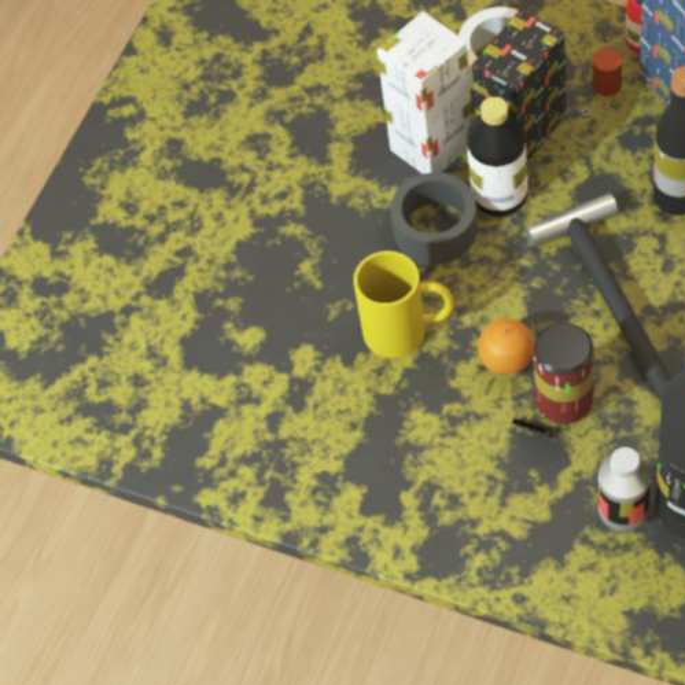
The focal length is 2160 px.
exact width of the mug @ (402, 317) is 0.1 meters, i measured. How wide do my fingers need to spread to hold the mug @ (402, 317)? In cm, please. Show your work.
Real span = 10.0 cm (your figure)
There's nothing to calculate: the width is 10.0 cm.
